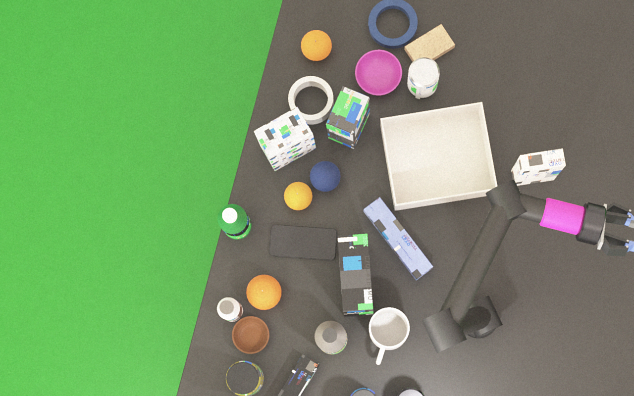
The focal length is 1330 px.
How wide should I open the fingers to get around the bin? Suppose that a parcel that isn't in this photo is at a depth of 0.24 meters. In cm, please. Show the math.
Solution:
Distance ≈ 290.2 cm
Opposite edges: (387, 164), (489, 148)
Size in pixels = √((489 − 387)² + (164 − 148)²) = 103 px
True size = distance × size in pixels ÷ focal length = 290.2 × 103 ÷ 1330 = 22.5 cm
